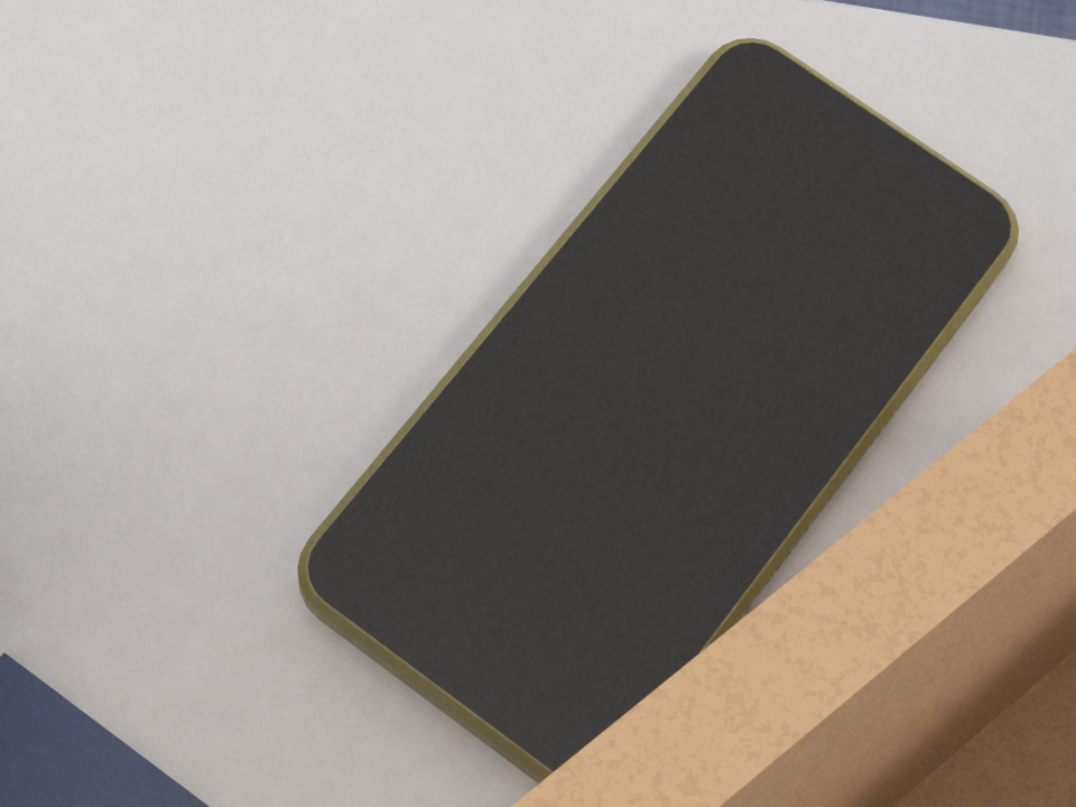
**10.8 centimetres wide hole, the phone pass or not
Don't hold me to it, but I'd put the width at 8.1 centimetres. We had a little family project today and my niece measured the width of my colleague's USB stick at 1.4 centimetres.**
yes

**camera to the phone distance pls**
50.5 centimetres from the camera.

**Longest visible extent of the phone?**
Somewhere around 15.2 centimetres.

